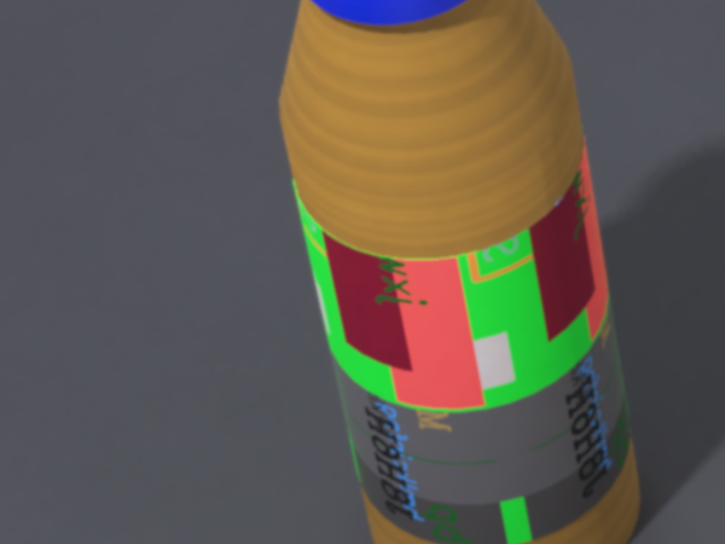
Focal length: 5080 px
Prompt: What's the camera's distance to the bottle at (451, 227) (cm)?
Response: Around 72.4 cm.

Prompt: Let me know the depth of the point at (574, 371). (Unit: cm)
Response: The camera is 75.6 cm from the point at (574, 371).

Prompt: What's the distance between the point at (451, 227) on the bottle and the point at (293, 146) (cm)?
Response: Around 2.6 cm, point to point.

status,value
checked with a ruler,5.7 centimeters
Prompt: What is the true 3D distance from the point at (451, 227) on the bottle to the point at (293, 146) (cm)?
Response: Straight line: 5.7 cm.

